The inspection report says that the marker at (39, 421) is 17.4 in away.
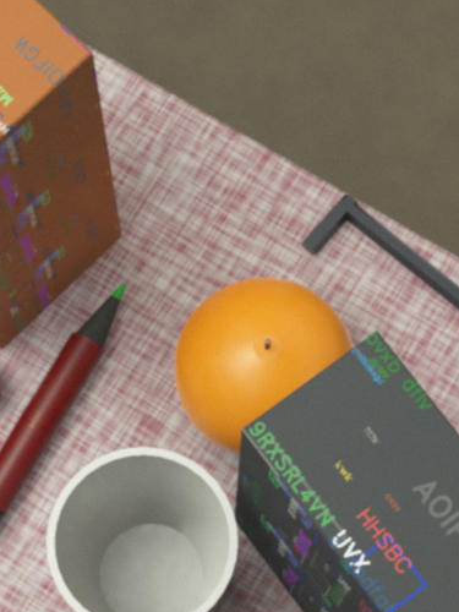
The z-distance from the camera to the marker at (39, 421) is 17.4 in.
